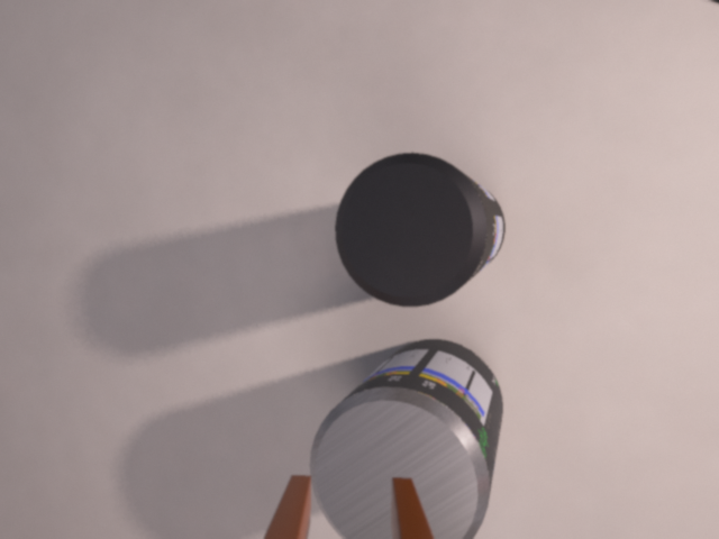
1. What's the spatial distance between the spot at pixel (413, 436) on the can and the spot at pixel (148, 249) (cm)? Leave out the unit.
24
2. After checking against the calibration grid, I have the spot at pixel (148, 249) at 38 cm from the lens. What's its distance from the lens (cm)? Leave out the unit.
38
